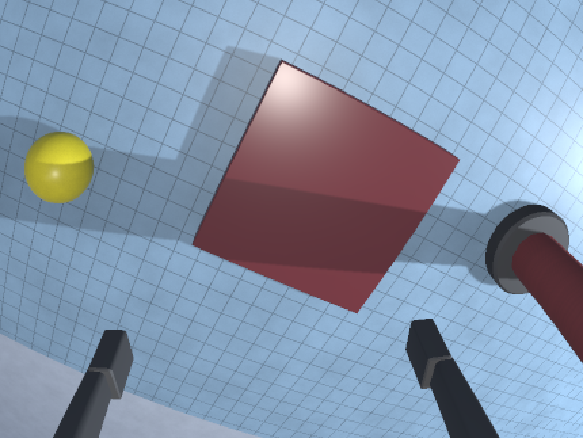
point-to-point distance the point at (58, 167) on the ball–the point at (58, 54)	96 mm
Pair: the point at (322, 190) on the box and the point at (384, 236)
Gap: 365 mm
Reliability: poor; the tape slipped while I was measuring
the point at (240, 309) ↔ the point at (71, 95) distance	243 mm
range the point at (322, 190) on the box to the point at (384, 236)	66 mm
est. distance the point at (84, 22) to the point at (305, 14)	169 mm
